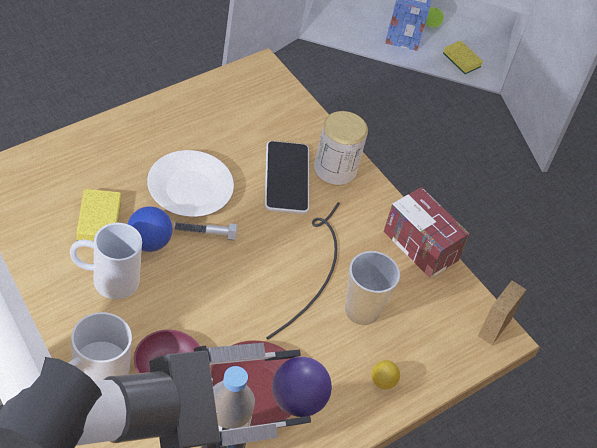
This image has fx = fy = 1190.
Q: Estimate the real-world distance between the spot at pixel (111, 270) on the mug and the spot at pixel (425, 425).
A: My estimate is 1.151 m.
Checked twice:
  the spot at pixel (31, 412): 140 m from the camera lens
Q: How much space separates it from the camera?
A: That 140 m doesn't fit this picture. I'd estimate 1.079 m.
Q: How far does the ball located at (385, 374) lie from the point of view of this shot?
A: It's roughly 1.743 m from the lens.
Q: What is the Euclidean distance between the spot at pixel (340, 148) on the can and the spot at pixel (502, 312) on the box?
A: The distance is about 0.379 m.
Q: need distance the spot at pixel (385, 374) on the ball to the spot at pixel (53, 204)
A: Looks like 0.598 m.
